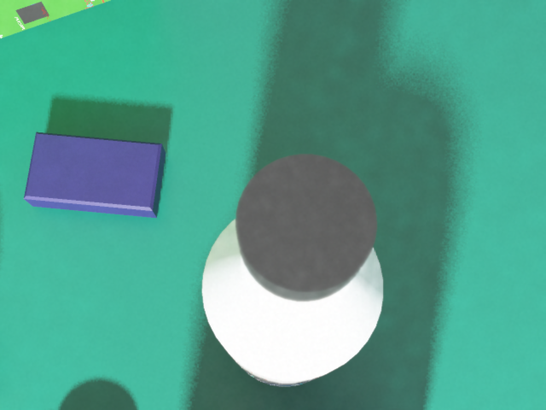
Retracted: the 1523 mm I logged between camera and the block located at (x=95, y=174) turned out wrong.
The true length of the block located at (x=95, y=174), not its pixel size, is 67 mm.
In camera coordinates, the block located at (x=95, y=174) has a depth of 384 mm.
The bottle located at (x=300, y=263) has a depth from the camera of 157 mm.
